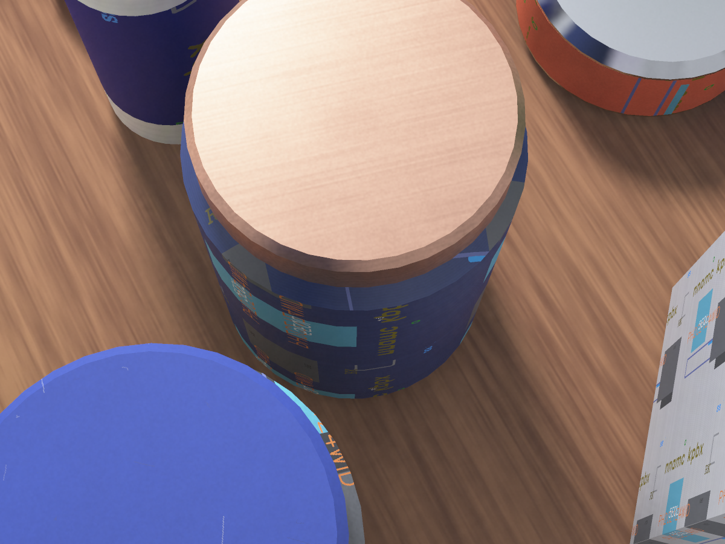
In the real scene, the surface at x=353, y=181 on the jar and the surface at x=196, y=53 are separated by 10.8 cm, point to point.
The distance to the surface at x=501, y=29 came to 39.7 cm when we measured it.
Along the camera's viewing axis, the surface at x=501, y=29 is 39.7 cm out.
